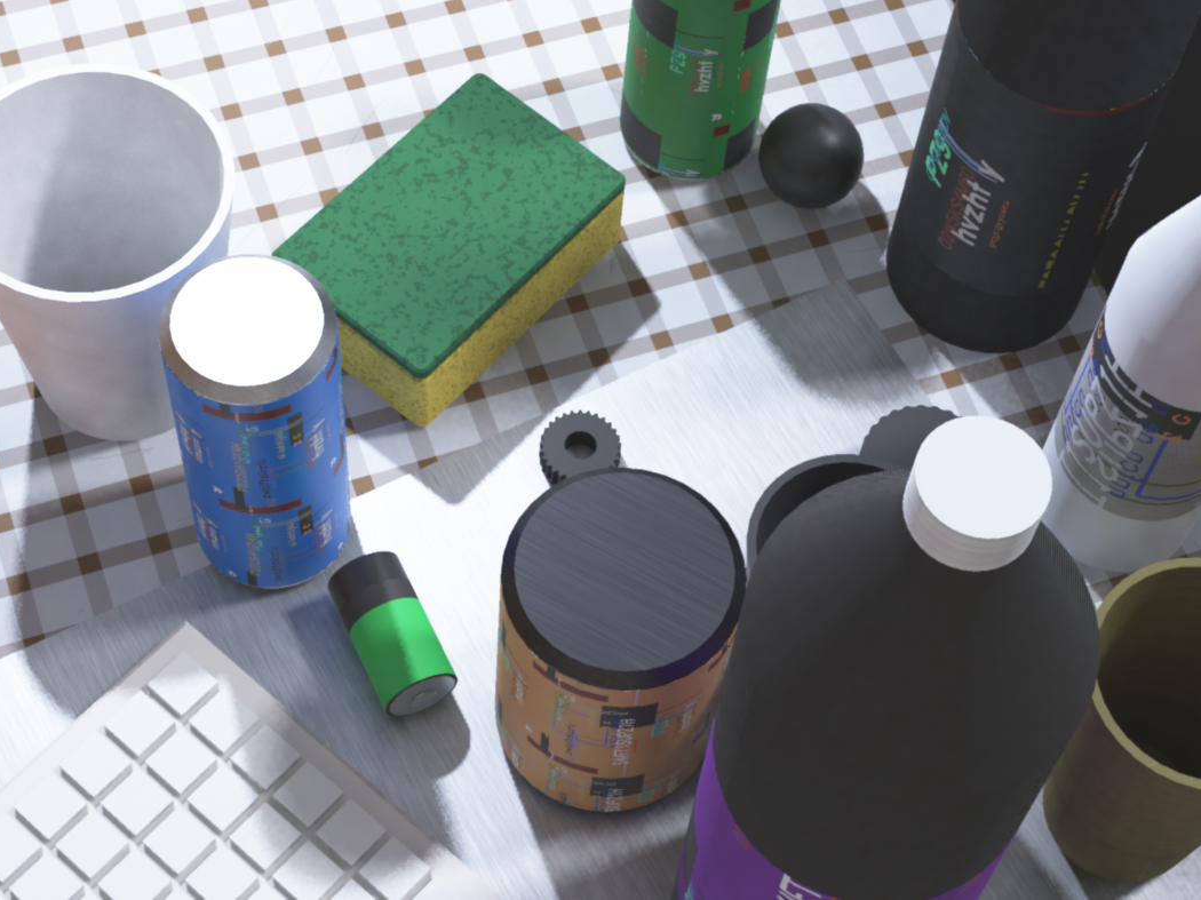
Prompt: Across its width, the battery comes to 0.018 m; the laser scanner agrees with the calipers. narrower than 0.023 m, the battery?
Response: yes

